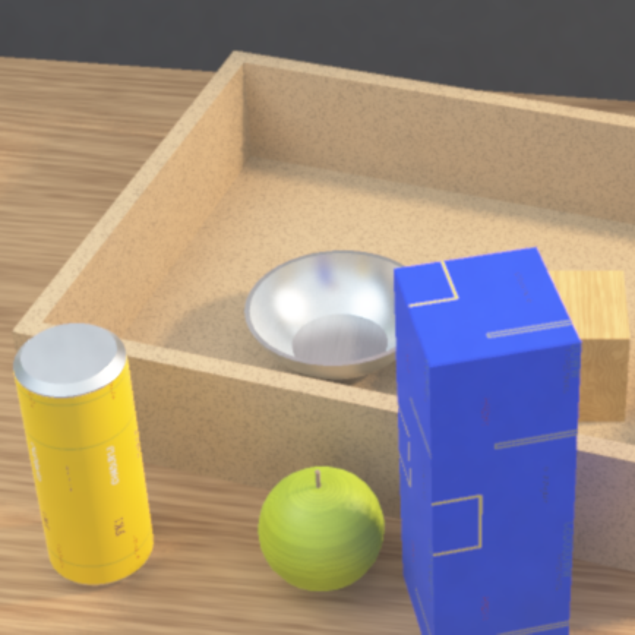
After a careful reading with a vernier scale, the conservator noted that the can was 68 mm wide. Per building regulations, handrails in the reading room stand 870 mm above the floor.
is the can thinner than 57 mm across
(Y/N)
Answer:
N
